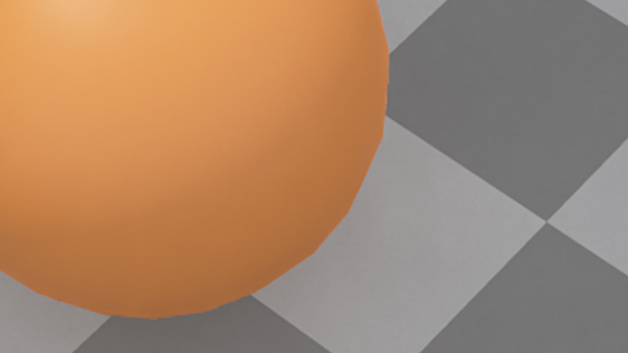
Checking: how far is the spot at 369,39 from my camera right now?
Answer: Around 35.8 centimeters
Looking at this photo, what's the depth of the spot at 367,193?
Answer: Around 40 centimeters
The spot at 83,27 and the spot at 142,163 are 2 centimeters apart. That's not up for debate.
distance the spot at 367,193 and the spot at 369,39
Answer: Around 4.7 centimeters
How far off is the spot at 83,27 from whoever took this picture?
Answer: Around 33.9 centimeters
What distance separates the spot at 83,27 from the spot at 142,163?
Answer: 2 centimeters
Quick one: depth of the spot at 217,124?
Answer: Around 34 centimeters
